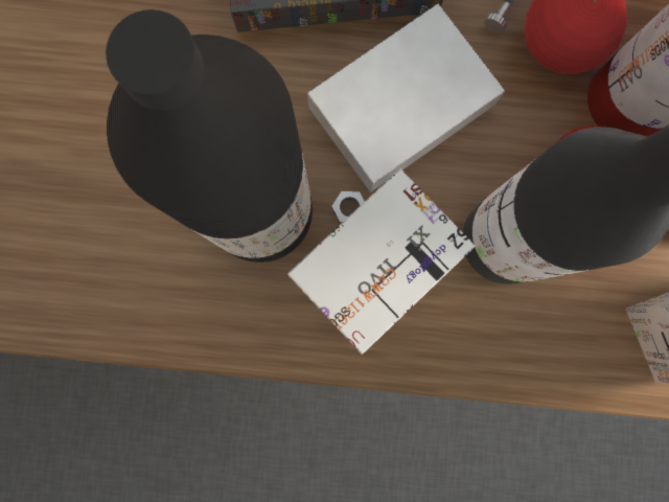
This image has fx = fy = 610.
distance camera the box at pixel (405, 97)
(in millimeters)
490 mm
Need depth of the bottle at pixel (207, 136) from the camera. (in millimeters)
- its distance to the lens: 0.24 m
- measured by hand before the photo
240 mm
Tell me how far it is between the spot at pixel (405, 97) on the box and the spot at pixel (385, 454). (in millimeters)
904 mm
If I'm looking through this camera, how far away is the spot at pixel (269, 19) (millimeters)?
511 mm
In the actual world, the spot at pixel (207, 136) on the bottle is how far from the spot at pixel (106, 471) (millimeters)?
1161 mm
